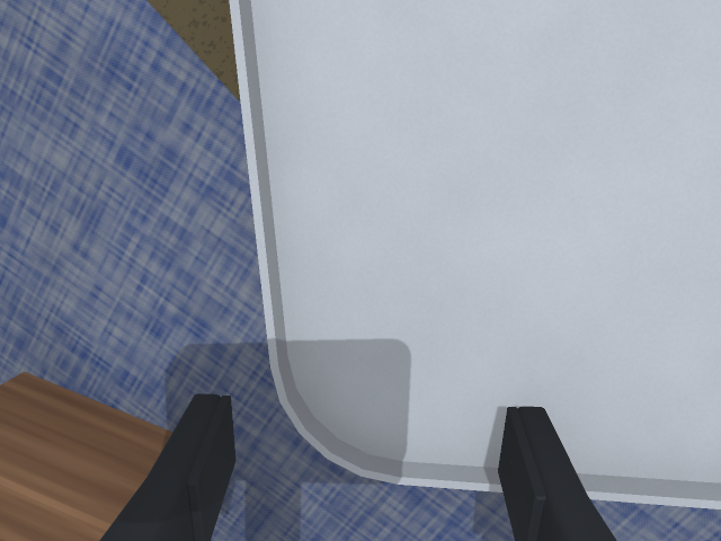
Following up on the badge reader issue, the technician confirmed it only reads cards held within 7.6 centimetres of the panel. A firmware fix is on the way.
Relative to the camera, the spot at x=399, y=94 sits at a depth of 14.8 centimetres.
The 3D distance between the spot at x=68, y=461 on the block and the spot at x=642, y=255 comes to 16.5 centimetres.
